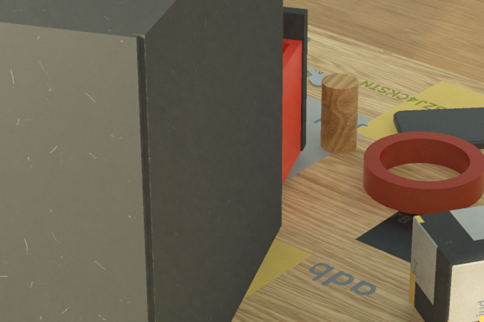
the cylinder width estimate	3.1 cm
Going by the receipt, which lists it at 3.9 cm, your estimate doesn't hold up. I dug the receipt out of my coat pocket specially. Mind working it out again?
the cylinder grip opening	3.9 cm
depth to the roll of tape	146.8 cm
